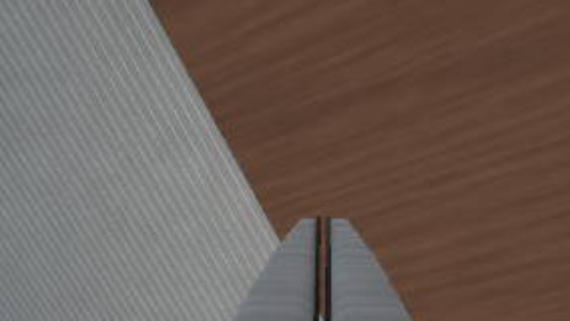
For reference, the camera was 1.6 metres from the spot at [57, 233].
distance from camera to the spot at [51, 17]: 1.341 metres
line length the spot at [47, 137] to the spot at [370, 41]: 1.286 metres
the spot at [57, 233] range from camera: 1.6 metres
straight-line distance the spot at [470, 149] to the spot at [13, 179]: 1.436 metres
